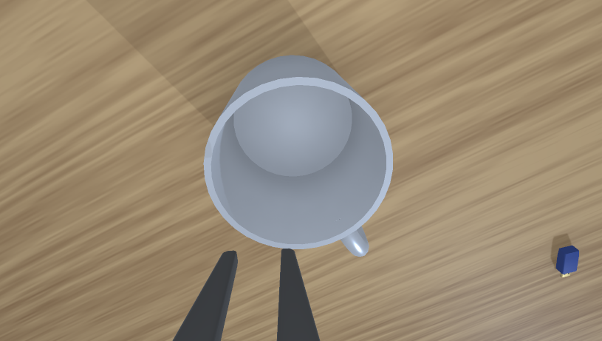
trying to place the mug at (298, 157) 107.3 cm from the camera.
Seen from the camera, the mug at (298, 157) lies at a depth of 21.6 cm.
